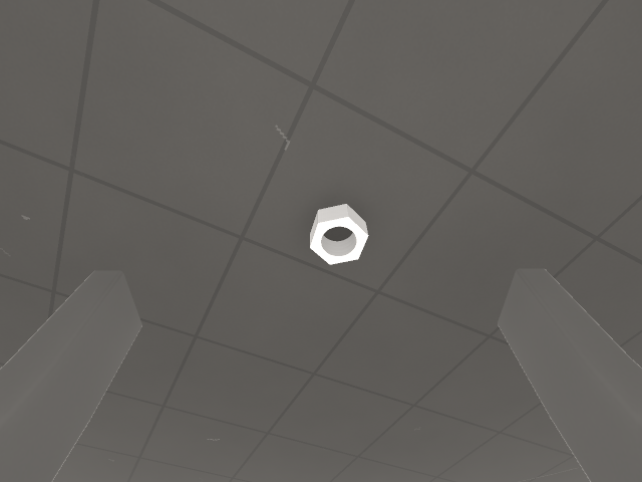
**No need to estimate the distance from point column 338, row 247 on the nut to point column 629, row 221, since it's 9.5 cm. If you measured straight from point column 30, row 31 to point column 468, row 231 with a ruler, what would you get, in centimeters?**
About 13.2 cm.

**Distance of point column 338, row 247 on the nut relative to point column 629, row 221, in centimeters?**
9.5 cm.

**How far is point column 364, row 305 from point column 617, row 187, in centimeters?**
About 8.9 cm.

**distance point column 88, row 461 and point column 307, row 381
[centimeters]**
About 14 cm.

